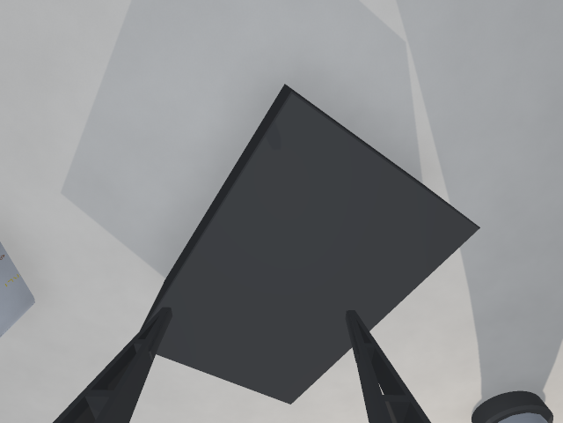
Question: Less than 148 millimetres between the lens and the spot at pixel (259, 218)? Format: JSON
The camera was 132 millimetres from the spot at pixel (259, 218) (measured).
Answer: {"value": true}

